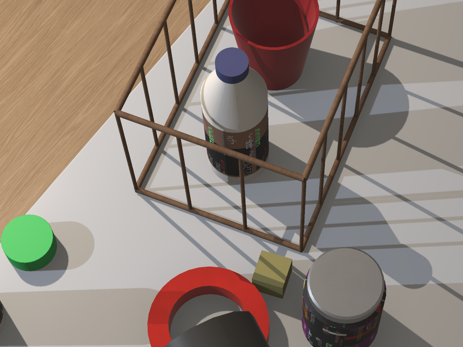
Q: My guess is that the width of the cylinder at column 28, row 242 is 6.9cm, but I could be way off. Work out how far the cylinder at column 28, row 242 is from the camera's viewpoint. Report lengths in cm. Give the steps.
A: True size ≈ 5.0 cm
Edge pixels: (5, 254), (52, 231)
Size in the image = sqrt((52 - 5)^2 + (254 - 231)^2) = 52 px
Focal length ≈ 1200 px
Depth = focal length * true size / size in the image = 1200 * 5.0 / 52 = 115.4 cm
